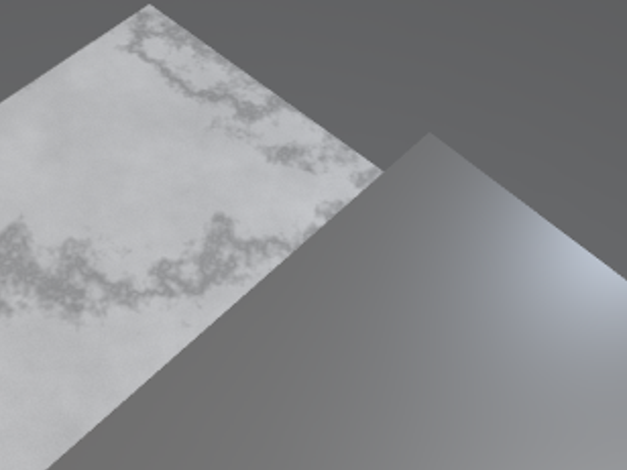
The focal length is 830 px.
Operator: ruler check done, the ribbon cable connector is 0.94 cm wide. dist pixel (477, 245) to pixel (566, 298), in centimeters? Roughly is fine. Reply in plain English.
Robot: They're about 5 cm apart.
